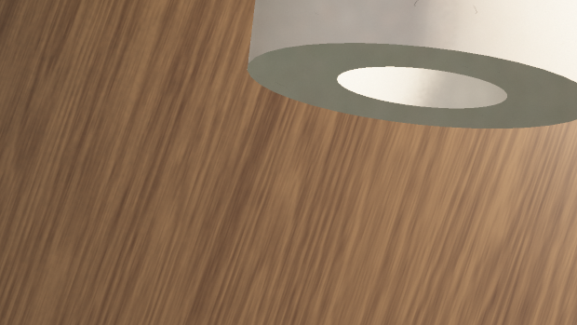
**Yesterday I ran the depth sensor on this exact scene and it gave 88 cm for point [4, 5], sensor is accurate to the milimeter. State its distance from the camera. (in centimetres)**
88 cm.

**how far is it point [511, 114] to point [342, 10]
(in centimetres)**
Approximately 5.4 cm.

